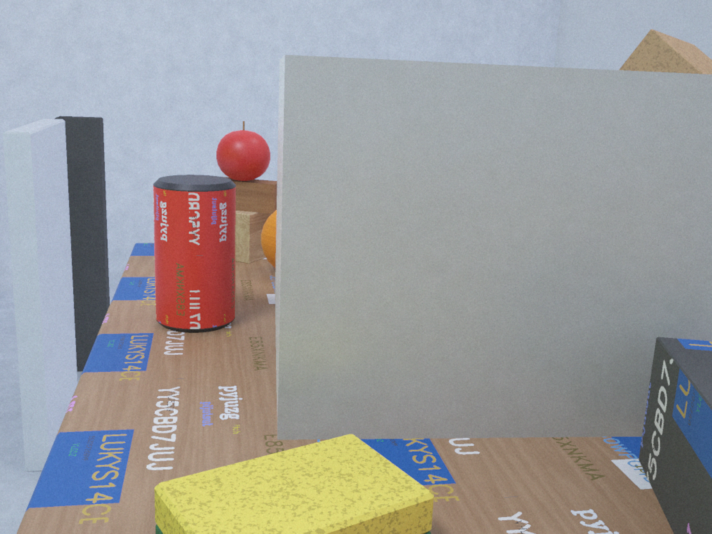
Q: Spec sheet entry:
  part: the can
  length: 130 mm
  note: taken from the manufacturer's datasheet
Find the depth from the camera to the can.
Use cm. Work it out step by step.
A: Real size = 13.0 cm (from the question)
Opposite edges: (194, 174), (194, 332)
Apparent size = 332 - 174 = 158 px
Focal length ≈ 780 px
Depth = focal length · real size / apparent size = 780 · 13.0 / 158 = 64.2 cm
